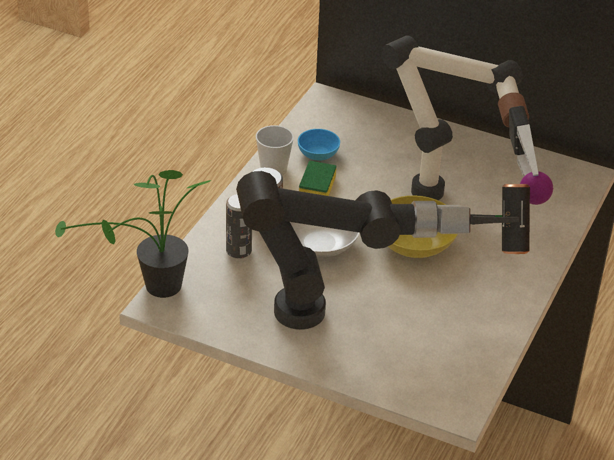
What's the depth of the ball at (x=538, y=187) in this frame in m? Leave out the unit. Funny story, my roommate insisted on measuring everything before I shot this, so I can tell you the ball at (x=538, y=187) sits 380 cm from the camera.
3.8
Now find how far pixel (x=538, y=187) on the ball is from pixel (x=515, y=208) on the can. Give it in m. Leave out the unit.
0.13
